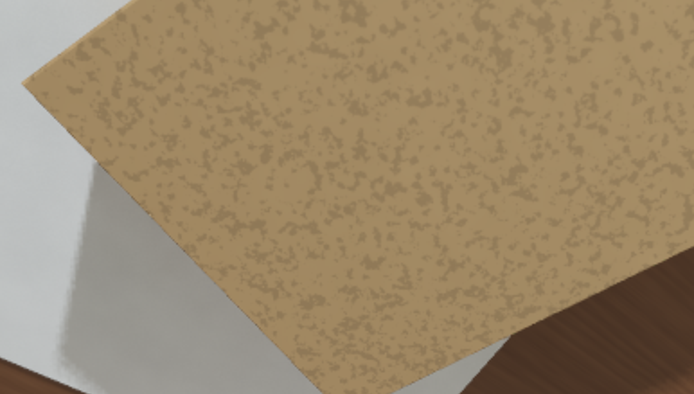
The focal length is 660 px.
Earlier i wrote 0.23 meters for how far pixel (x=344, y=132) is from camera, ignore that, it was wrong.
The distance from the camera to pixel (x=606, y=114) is 0.15 meters.
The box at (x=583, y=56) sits 0.15 meters from the camera.
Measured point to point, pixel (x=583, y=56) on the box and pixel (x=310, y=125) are 0.07 meters apart.
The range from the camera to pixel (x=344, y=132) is 0.17 meters.
